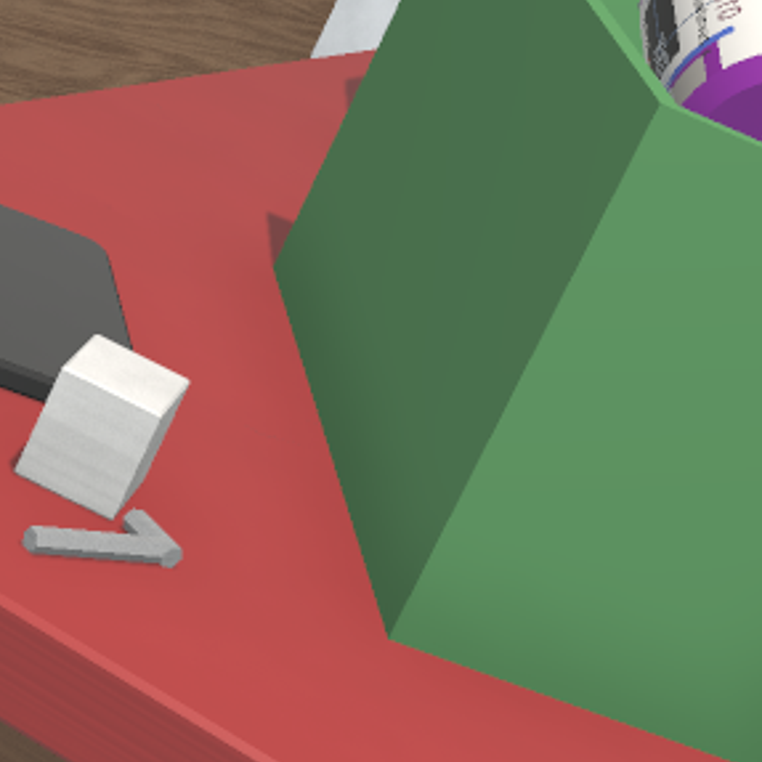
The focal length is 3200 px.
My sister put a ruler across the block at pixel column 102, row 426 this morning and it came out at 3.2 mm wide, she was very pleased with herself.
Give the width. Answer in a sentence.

I think there's been a mix-up: it looks like 3.2 centimeters, not 3.2 mm.

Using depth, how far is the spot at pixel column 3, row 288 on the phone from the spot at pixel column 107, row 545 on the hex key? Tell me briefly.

16.2 centimeters or so.

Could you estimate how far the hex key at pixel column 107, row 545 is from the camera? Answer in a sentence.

It's roughly 84.8 centimeters from the lens.

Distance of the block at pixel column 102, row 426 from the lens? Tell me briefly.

86.9 centimeters.

